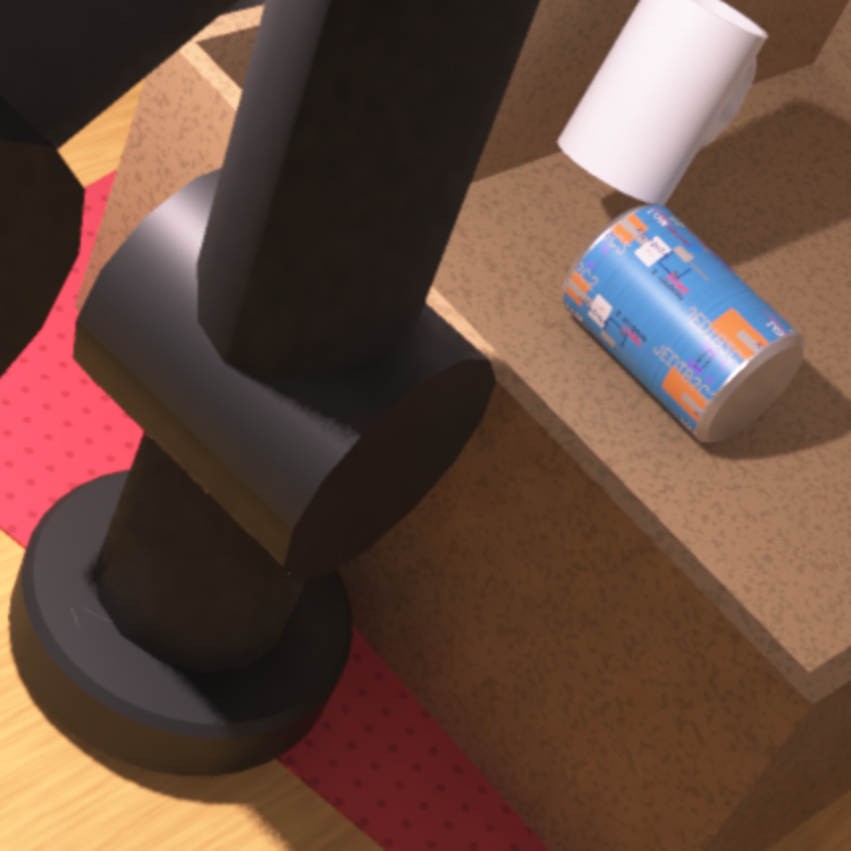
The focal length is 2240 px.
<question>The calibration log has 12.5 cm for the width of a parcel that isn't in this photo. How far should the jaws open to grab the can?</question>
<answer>~7.2 cm</answer>
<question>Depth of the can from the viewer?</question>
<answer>~112 cm</answer>
